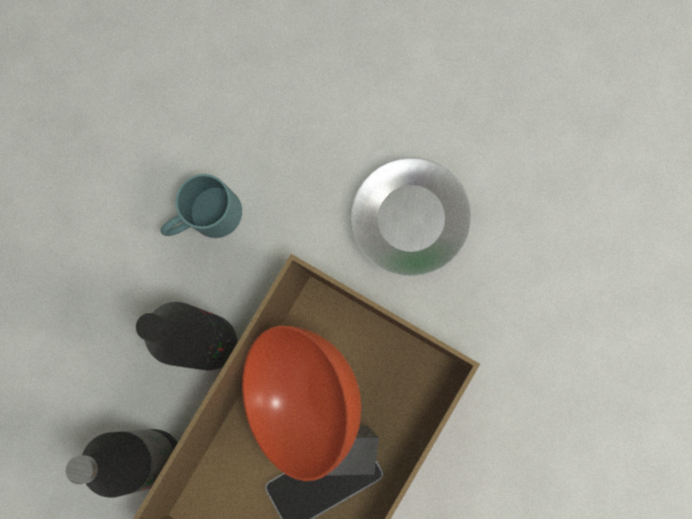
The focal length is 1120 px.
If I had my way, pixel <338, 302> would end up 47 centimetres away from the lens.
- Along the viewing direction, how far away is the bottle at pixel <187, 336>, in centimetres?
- 129 centimeters
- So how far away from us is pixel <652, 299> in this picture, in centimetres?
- 146 centimeters
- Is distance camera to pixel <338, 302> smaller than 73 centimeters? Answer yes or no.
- No
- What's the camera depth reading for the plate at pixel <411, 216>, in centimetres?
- 150 centimeters
